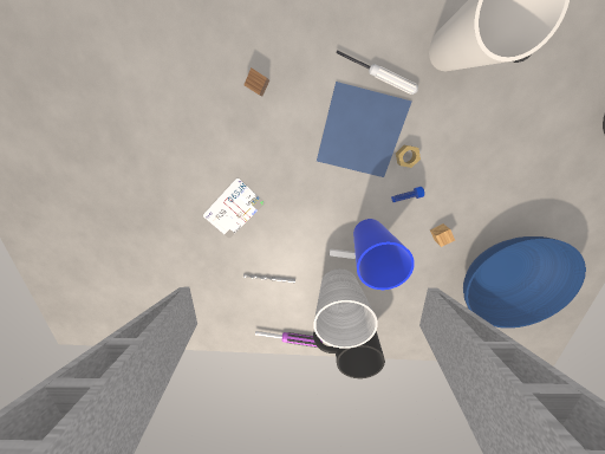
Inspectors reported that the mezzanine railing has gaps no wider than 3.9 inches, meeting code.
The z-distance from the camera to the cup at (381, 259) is 13.6 inches.
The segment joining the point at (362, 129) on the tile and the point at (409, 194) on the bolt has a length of 4.3 inches.
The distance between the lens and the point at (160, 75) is 11.9 inches.
